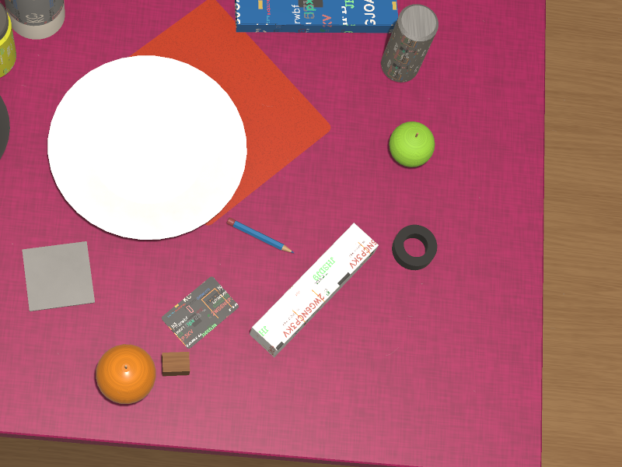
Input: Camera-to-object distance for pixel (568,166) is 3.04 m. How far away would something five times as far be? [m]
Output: That would be 15.2 m.
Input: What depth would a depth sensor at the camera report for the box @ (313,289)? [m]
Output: Depth: 1.97 m.
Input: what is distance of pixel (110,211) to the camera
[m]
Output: 2 m from the camera.
